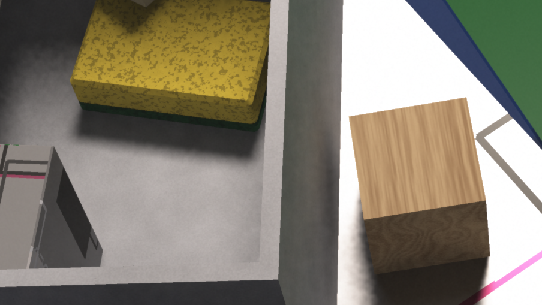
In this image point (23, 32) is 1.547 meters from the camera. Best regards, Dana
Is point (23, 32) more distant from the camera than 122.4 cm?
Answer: Yes.
